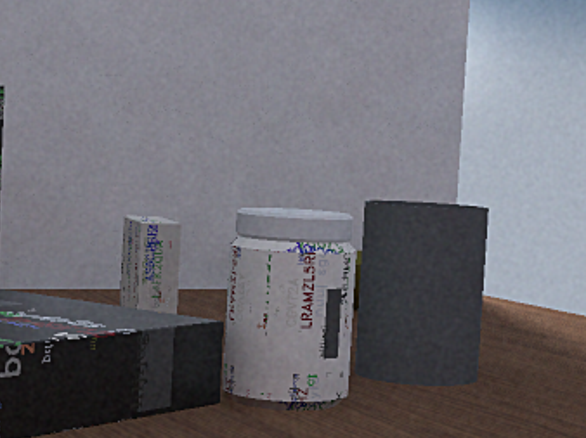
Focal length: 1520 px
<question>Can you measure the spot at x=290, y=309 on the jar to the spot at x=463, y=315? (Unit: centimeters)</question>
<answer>approx. 16.5 centimeters</answer>
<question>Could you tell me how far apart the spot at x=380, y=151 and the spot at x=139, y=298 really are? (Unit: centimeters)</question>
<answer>approx. 51.9 centimeters</answer>
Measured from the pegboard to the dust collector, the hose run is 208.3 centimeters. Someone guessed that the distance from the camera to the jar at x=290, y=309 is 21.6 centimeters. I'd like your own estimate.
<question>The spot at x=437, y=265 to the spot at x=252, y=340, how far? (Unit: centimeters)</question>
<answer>approx. 15.8 centimeters</answer>
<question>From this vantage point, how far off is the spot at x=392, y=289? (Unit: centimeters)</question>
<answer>approx. 93.2 centimeters</answer>
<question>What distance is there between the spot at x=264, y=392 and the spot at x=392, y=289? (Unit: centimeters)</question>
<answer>approx. 14.8 centimeters</answer>
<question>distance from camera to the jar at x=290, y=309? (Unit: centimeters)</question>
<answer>approx. 81.1 centimeters</answer>
